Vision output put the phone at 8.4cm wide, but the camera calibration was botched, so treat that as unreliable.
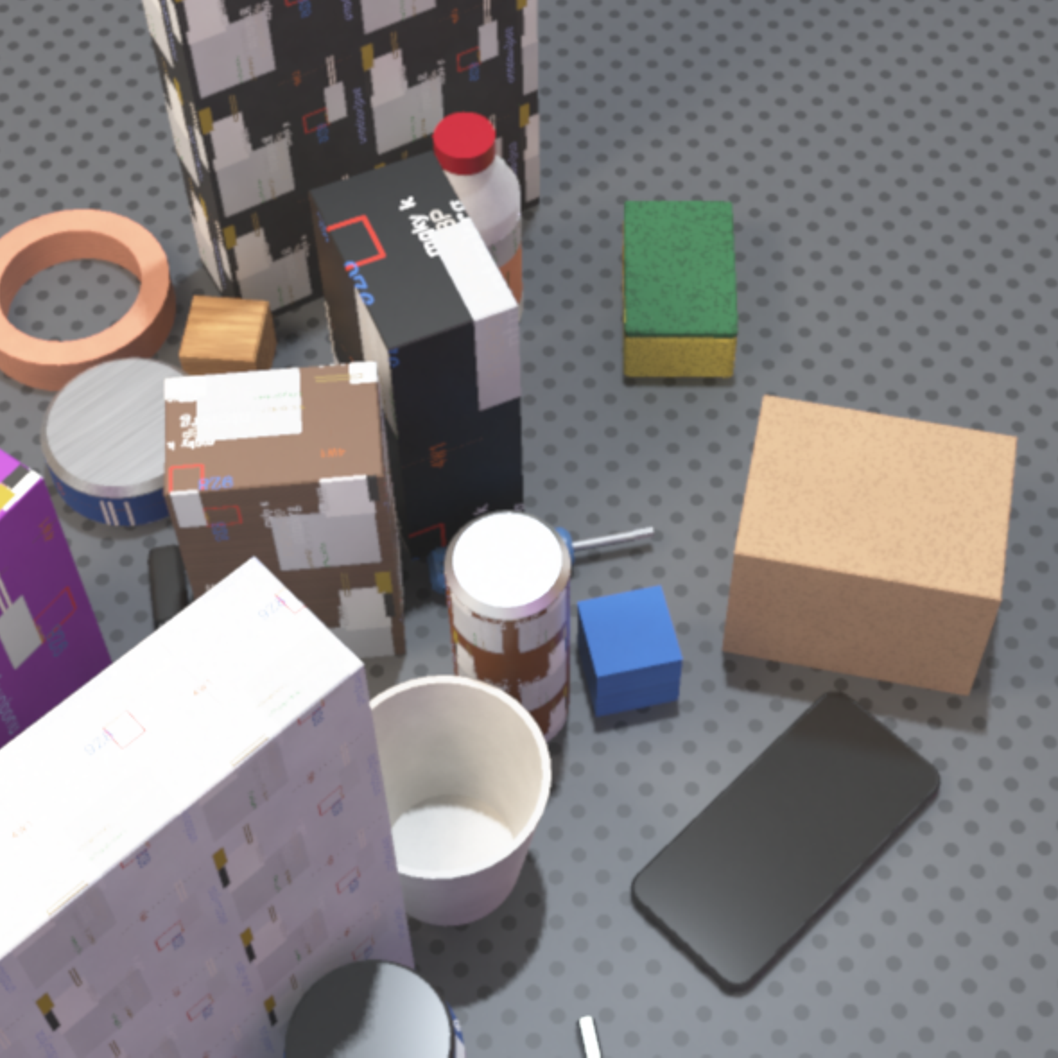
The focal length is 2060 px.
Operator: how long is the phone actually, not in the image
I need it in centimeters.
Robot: I'd put the phone at 14.3cm.
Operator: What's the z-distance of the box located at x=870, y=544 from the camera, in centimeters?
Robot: Around 92.1cm.
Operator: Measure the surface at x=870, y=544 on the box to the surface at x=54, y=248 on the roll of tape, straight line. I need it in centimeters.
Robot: 48.4cm
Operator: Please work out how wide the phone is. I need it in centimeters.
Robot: 7cm or so.
